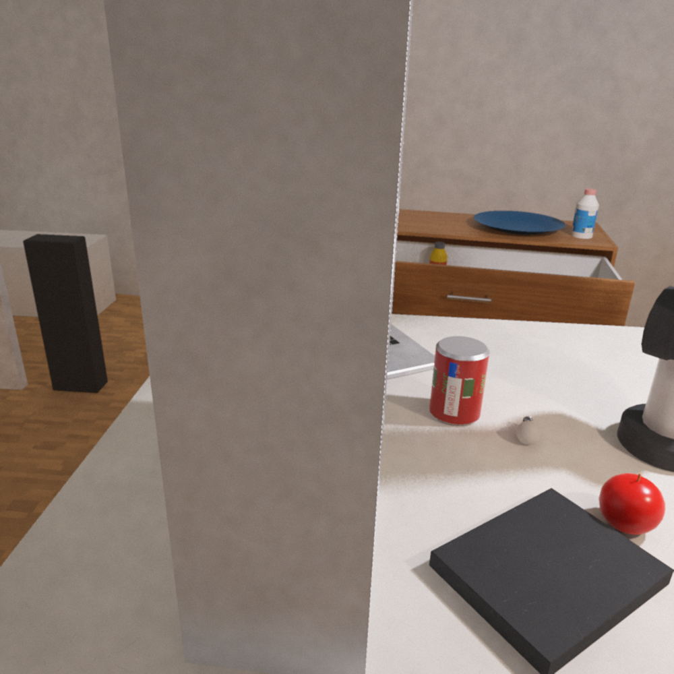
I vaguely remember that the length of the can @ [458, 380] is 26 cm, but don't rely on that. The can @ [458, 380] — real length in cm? 12.6 centimeters.
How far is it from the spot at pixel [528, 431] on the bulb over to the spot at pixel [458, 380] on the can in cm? 11.2 centimeters.
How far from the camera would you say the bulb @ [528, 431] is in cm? 77.7 centimeters.
